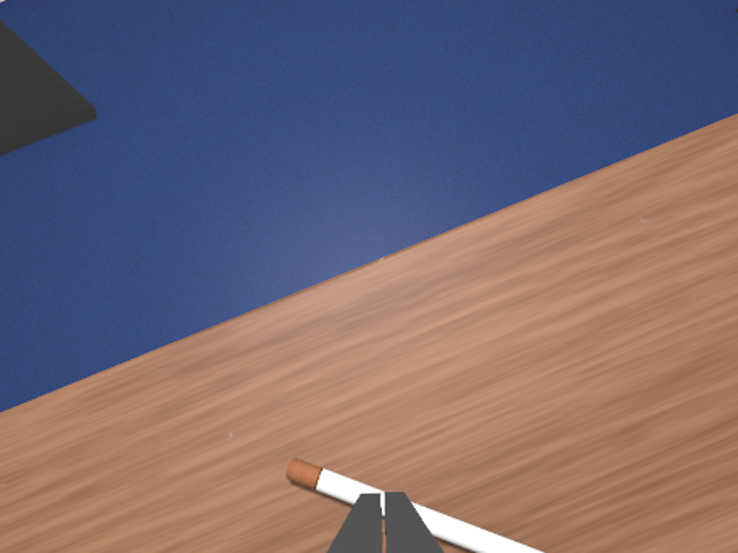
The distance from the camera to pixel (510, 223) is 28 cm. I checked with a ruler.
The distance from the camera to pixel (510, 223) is 28 cm.
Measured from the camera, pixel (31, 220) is 153.3 cm away.
